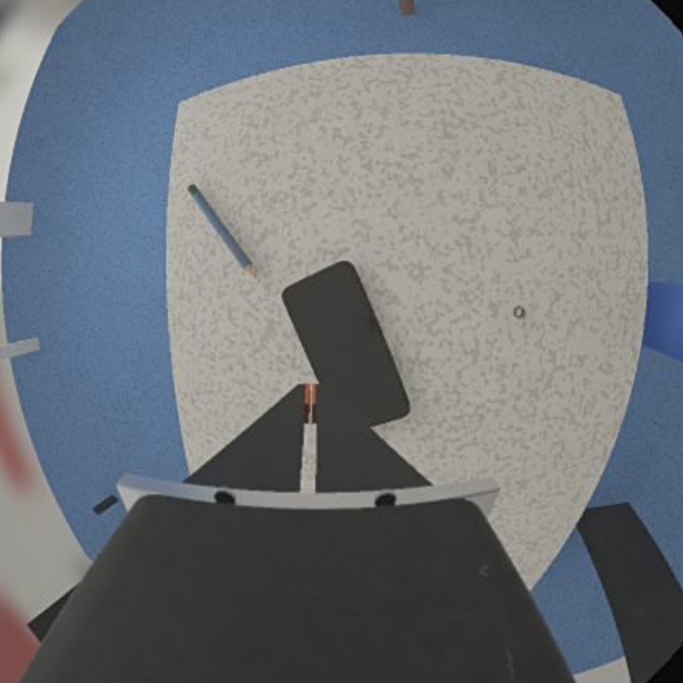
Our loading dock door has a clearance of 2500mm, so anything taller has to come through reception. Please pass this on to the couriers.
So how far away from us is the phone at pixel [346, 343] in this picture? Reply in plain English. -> Somewhere near 248mm.
